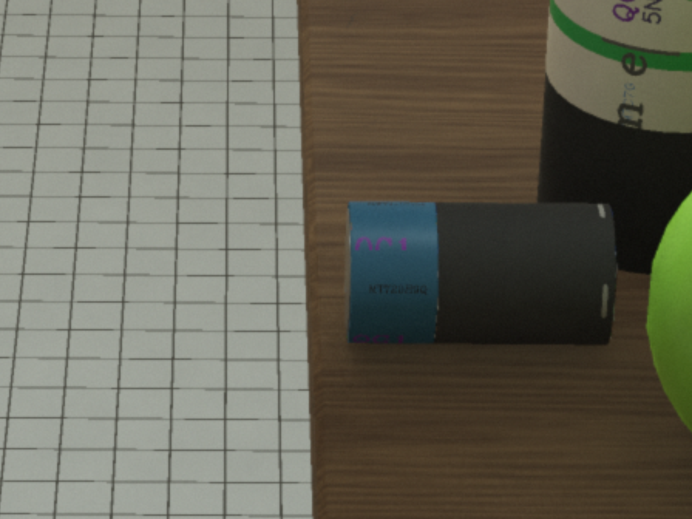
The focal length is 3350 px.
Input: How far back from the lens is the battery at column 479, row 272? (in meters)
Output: around 0.764 m
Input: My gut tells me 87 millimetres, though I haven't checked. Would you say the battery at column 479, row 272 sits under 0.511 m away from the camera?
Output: nope
